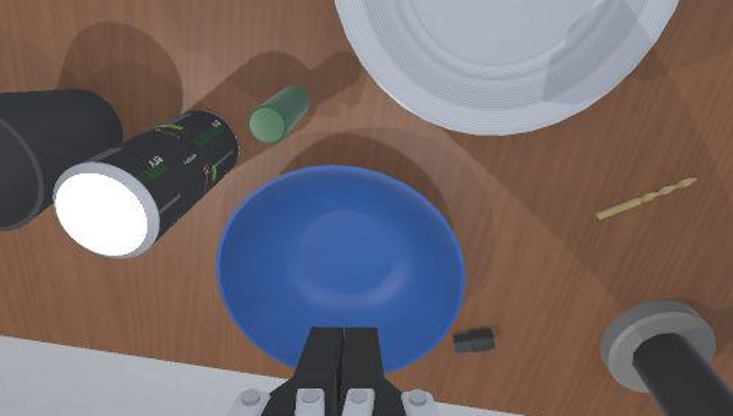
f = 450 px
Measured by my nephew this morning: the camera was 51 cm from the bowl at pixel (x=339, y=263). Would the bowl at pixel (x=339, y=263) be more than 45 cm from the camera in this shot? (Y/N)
Y

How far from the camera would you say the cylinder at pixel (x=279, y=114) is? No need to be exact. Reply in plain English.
In camera coordinates, the cylinder at pixel (x=279, y=114) has a depth of 35 cm.

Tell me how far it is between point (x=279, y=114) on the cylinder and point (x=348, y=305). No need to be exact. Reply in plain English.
As the crow flies, point (x=279, y=114) on the cylinder to point (x=348, y=305) is 26 cm.

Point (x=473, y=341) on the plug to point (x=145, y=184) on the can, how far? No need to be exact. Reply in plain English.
Taking depth into account, point (x=473, y=341) on the plug and point (x=145, y=184) on the can are 39 cm apart.

